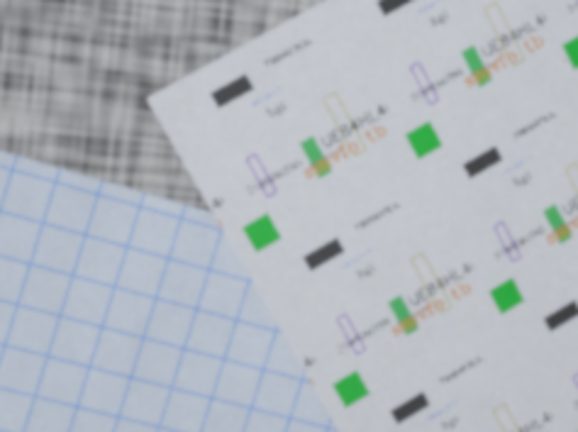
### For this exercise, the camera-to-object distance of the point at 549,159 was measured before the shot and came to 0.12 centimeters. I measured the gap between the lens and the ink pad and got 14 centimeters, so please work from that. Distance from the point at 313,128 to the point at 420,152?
3.1 centimeters

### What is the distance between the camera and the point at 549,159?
That 0.12 centimeters doesn't fit this picture. I'd estimate 21.8 centimeters.

